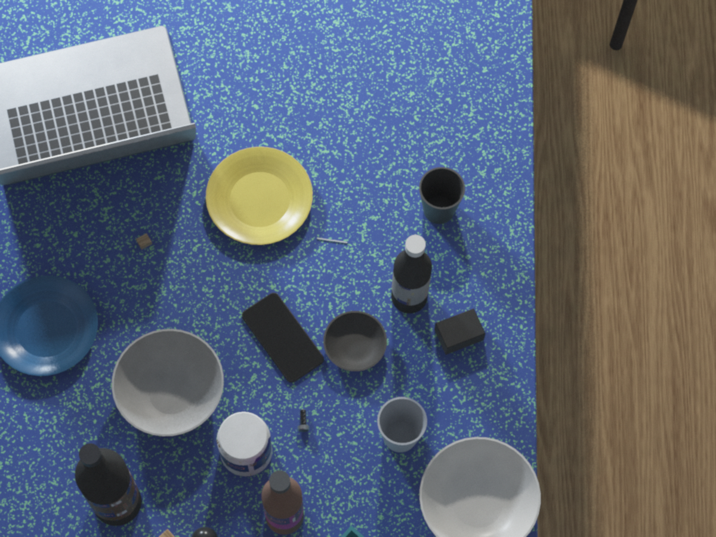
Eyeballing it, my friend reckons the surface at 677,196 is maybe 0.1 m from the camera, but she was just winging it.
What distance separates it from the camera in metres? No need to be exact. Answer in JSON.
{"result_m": 3.4}

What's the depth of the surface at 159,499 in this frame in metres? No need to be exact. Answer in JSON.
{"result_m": 2.5}

